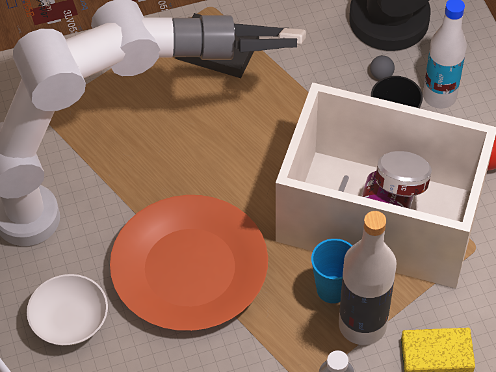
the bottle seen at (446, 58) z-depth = 218 cm
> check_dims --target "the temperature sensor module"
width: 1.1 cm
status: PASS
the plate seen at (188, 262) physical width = 25 cm
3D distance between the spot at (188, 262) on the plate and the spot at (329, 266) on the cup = 23 cm
